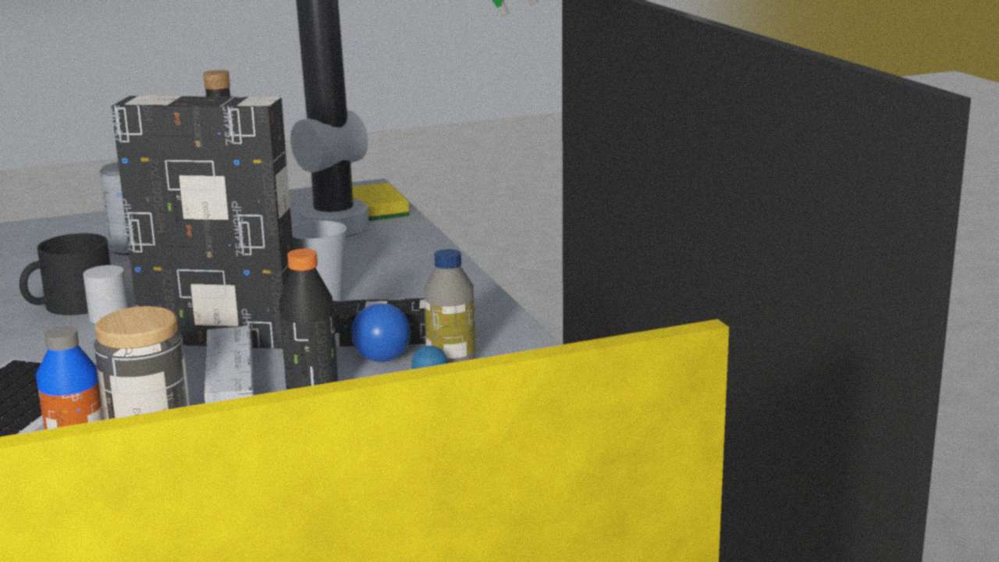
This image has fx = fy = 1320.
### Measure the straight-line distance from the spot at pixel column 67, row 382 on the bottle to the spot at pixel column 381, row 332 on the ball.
0.35 metres.

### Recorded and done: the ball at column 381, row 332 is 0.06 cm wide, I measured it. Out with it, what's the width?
It looks closer to 0.06 metres, so I'd double-check that 0.06 cm.

